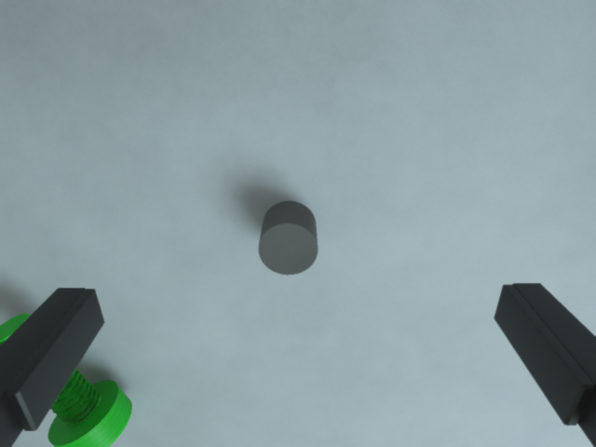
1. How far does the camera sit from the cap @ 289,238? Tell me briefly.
Around 15.8 centimeters.
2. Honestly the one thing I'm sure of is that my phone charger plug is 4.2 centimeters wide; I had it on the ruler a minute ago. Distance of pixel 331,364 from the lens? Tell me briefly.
Around 22 centimeters.
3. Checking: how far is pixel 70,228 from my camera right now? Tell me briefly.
The depth is 18.2 centimeters.
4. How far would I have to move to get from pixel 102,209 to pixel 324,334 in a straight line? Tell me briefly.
I'd say 12.4 centimeters.
